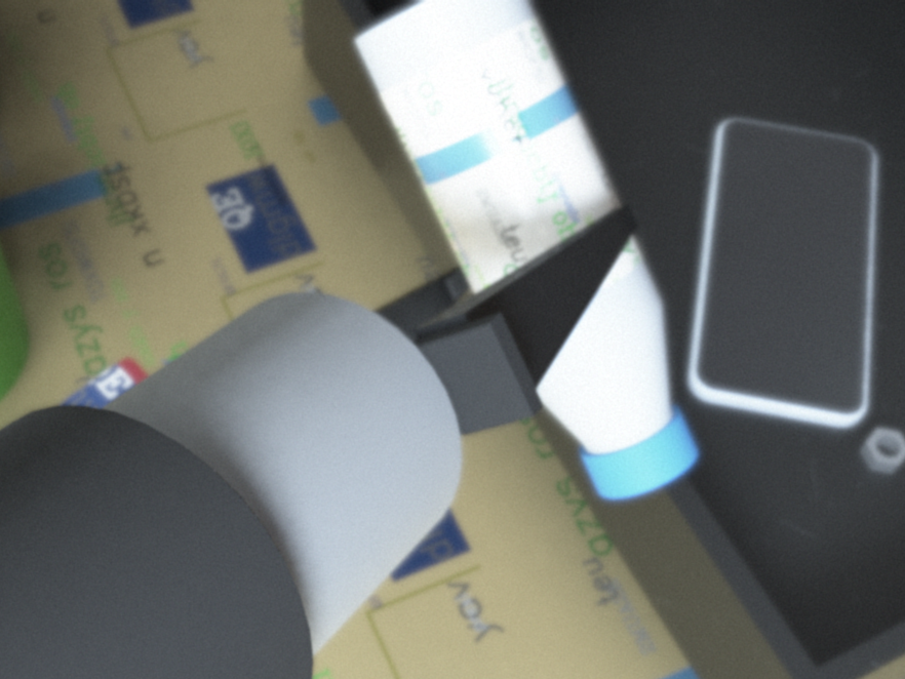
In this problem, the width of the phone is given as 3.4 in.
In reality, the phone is 3.4 in wide.
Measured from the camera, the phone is 27.3 in away.
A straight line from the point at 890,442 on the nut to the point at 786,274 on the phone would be 3.9 in long.
